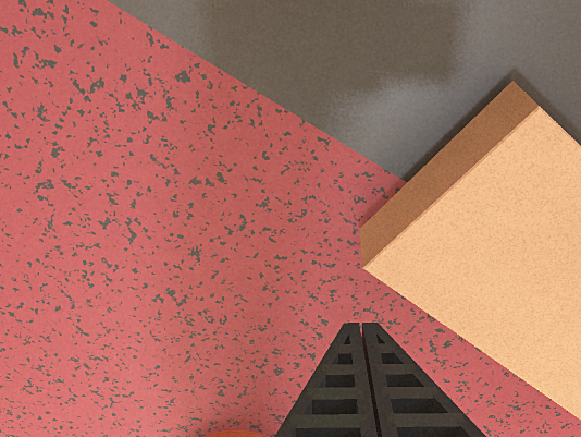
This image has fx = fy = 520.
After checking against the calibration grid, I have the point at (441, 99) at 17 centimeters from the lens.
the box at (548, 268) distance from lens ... 17 centimeters
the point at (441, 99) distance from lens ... 17 centimeters
